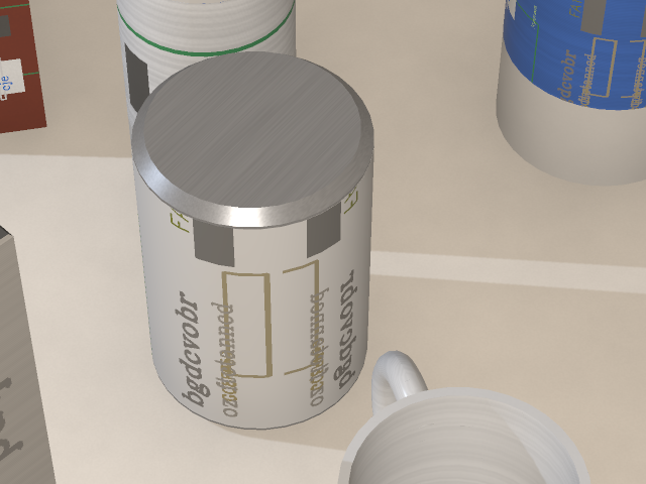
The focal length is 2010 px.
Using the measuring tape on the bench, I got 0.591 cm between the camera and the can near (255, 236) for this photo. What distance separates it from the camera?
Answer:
0.591 cm can't be right. It looks like about 0.591 metres.
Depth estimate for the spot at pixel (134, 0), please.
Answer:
0.649 metres.
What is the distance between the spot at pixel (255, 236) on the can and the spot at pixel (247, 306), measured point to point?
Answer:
0.033 metres.
